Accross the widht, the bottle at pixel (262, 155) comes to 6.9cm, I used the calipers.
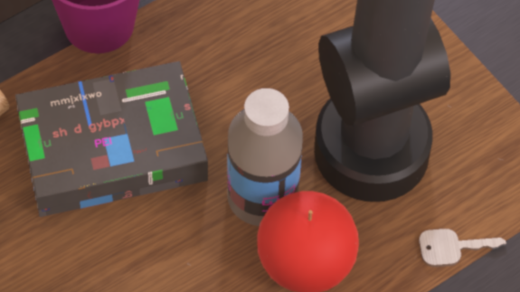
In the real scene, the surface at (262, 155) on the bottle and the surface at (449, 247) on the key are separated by 22.5cm, point to point.
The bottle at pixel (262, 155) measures 6.9cm across.
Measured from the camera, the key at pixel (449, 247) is 168.6cm away.
